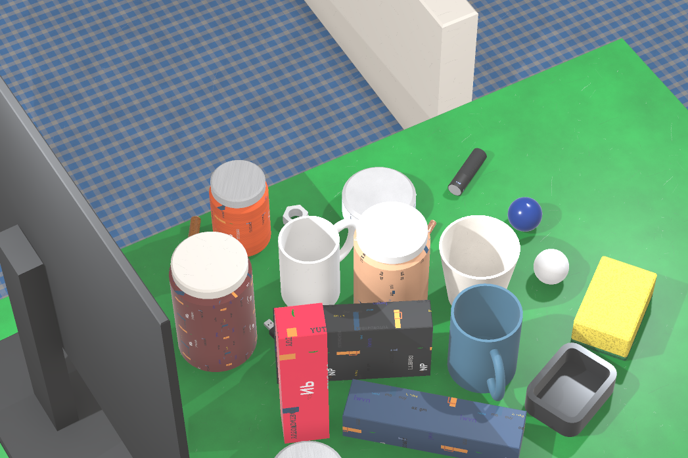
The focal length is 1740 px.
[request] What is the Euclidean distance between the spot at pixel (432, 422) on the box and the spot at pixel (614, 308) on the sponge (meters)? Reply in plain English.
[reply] They're about 0.25 m apart.
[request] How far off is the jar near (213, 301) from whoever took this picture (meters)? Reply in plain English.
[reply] The jar near (213, 301) sits about 1.77 m away.
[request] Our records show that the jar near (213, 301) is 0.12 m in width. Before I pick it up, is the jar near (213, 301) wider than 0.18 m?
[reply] no
